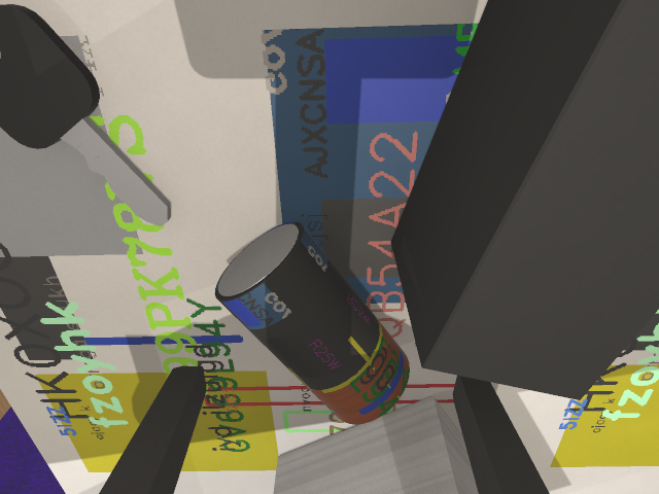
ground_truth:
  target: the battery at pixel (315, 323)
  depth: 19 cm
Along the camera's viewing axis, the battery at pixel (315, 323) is 19 cm out.
